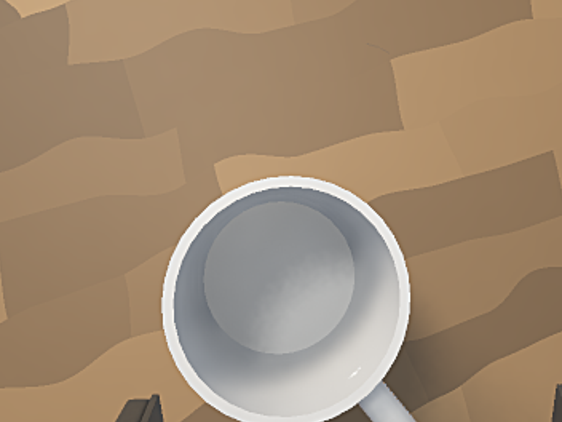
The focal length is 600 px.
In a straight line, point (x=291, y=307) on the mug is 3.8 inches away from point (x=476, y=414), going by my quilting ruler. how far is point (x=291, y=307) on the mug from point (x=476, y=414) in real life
3.8 inches
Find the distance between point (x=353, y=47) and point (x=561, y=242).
5.3 inches
